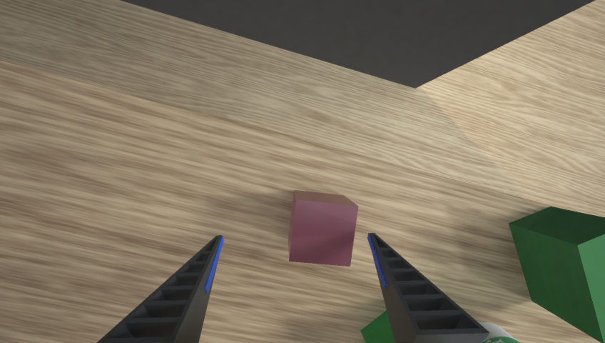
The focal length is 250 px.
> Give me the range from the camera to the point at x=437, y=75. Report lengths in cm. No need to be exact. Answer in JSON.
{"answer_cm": 75}
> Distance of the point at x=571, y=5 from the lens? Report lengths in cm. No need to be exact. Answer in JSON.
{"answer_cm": 40}
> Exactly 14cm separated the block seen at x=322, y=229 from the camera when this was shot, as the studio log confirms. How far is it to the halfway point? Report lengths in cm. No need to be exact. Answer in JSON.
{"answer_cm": 7}
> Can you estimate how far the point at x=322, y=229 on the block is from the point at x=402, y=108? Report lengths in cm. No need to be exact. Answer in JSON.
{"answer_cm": 88}
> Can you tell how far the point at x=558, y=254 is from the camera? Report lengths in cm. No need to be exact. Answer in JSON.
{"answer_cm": 16}
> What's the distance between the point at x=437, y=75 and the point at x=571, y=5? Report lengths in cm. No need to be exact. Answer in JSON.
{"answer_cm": 36}
